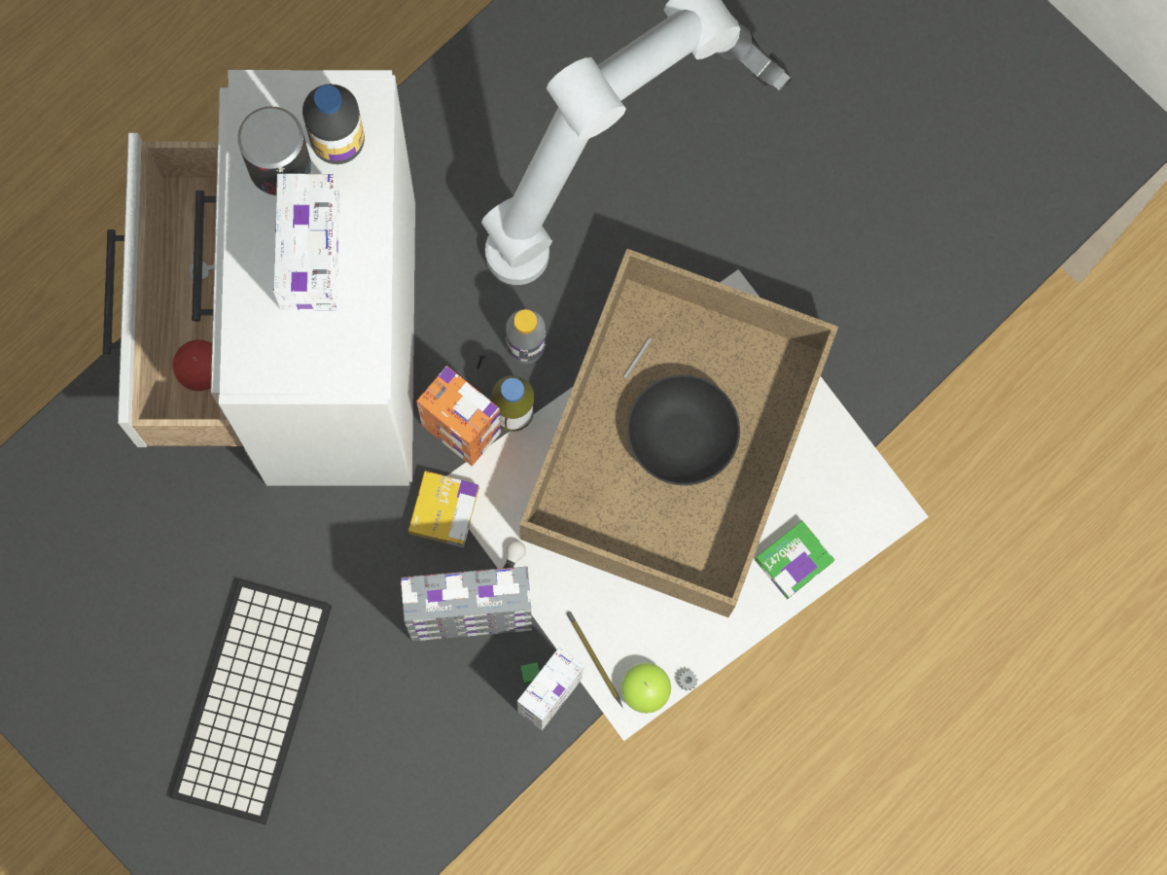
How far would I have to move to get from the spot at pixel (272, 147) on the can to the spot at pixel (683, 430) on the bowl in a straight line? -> about 0.81 m
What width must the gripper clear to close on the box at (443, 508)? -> about 0.08 m
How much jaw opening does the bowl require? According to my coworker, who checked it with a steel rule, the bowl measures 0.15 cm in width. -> Roughly 0.15 m. The 0.15 cm figure must have the wrong number or unit.
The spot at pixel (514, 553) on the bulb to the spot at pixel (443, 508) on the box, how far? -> about 0.11 m
